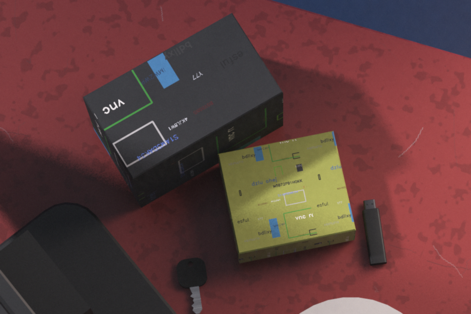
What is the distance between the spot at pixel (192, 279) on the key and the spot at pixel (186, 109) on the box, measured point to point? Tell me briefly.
Roughly 123 mm.

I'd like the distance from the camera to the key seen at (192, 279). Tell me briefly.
Approximately 1204 mm.

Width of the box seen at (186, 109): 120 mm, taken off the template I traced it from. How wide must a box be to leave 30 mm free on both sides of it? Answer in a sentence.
That comes to 180 mm.

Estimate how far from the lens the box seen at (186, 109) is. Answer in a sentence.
The depth is 1137 mm.

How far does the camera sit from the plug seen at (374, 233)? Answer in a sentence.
That's 1184 mm.

